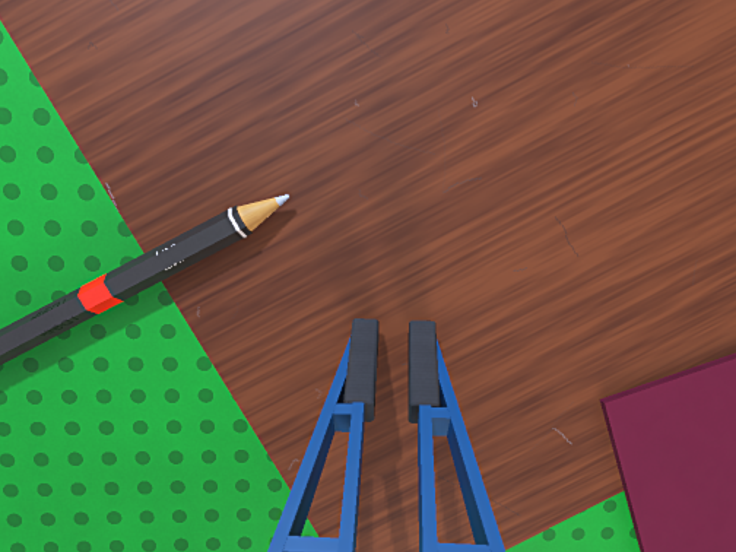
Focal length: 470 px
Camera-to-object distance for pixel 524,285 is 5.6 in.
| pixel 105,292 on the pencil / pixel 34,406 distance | 1.8 in |
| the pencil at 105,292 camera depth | 5.1 in |
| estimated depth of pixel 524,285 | 5.6 in |
